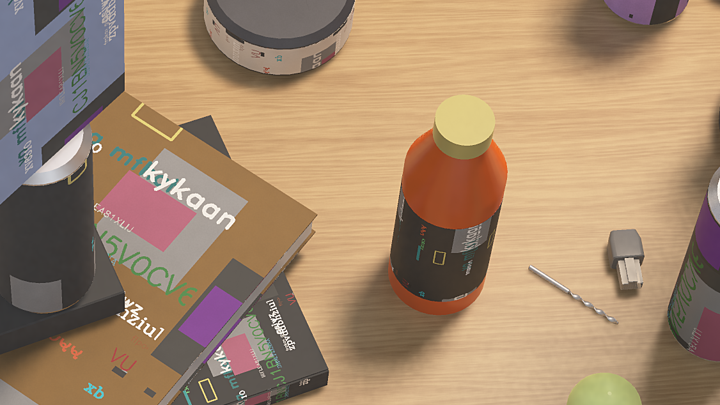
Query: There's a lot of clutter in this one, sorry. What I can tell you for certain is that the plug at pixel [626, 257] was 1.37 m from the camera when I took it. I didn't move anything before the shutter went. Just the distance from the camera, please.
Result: 1.37 m
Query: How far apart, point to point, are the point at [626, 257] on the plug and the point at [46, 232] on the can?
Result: Roughly 0.31 m
